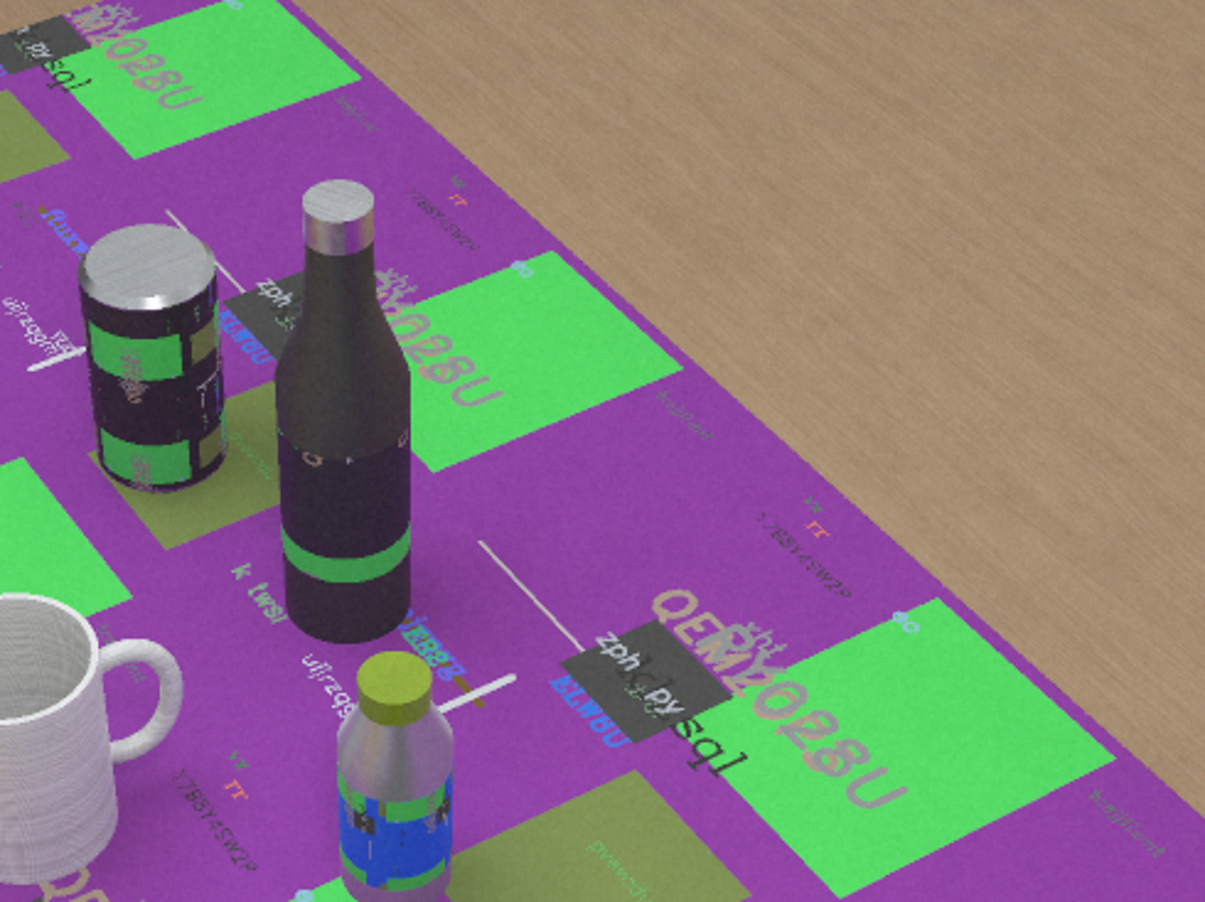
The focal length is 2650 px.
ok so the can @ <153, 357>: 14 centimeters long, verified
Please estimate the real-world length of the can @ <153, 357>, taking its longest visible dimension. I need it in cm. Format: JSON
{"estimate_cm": 14}
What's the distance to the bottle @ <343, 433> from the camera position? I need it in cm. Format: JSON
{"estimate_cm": 121.9}
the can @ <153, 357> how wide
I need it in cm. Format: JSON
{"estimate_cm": 6.6}
